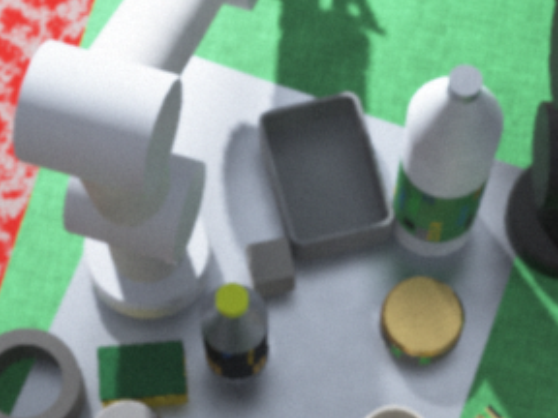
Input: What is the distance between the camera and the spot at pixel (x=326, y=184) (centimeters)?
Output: Approx. 162.5 cm.
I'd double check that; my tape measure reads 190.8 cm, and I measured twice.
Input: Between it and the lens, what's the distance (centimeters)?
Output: 190.8 cm.
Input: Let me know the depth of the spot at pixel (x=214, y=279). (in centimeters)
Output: Approx. 186.3 cm.
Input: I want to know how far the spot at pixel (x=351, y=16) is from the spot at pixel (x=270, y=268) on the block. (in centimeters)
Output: Approx. 38.6 cm.
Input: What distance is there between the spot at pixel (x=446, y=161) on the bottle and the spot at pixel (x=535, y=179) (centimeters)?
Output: Approx. 16.3 cm.
